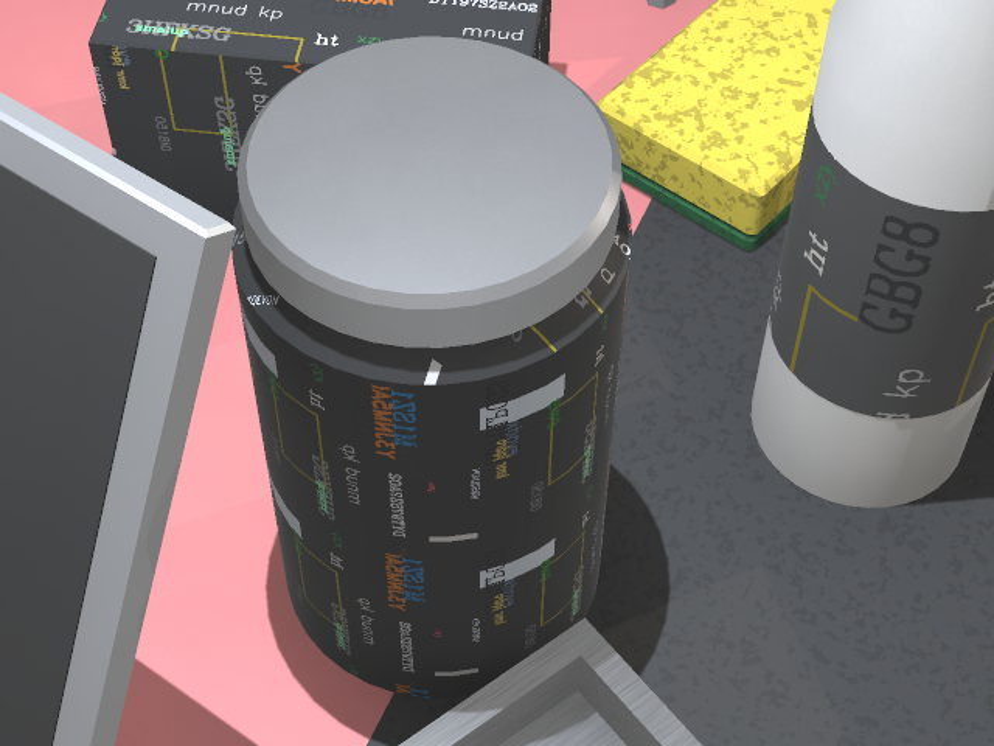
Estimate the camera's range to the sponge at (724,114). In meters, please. 0.522 m
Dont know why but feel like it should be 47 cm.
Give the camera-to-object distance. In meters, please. 0.522 m
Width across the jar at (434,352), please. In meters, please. 0.077 m
